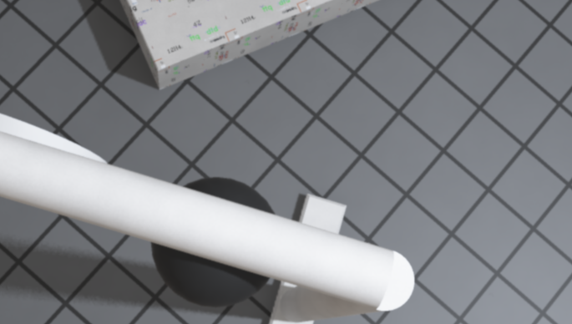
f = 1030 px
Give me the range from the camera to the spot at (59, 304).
About 73.3 cm
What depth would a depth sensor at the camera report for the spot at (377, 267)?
About 40.5 cm
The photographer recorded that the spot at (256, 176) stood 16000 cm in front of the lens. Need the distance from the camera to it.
It looks closer to 76.2 cm, so I'd double-check that 16000 cm.
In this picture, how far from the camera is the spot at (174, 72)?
About 73.5 cm
